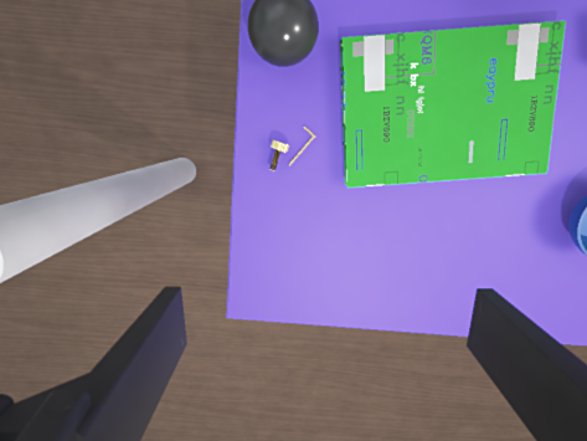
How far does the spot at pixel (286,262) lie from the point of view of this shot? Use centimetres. 42 cm.
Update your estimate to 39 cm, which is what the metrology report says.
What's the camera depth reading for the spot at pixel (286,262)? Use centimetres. 39 cm.
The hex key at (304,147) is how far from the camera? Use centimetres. 35.4 cm.
